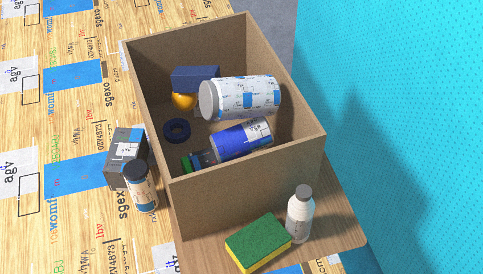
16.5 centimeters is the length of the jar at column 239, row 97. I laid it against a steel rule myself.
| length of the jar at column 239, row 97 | 16.5 centimeters |
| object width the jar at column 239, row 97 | 8.2 centimeters |
